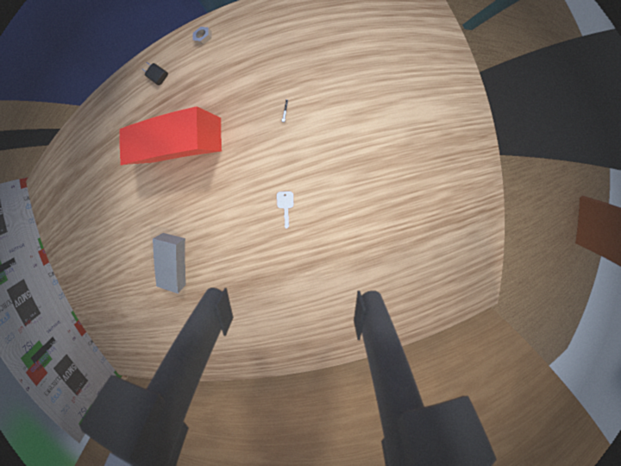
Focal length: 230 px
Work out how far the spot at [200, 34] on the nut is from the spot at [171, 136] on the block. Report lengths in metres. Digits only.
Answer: 0.193
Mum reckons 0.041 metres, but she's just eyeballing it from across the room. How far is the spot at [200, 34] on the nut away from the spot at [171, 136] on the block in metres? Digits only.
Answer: 0.193
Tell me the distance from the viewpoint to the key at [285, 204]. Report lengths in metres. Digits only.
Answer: 0.305
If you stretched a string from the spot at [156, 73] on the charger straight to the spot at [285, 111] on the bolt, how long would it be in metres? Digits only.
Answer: 0.217
